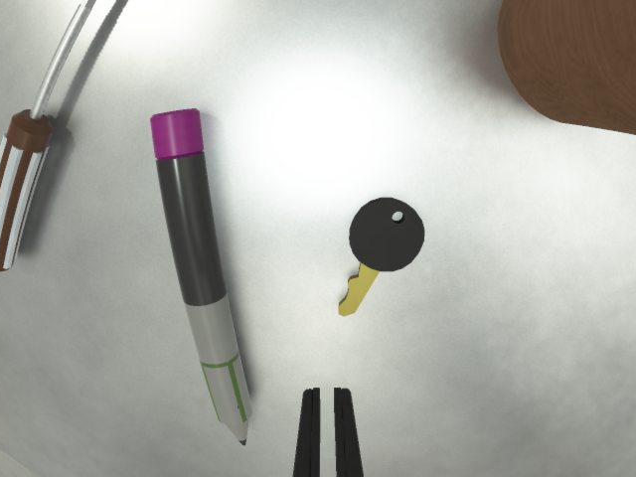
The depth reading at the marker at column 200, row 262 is 11.7 centimetres.
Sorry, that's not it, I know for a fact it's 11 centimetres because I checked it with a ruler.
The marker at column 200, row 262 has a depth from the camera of 11 centimetres.
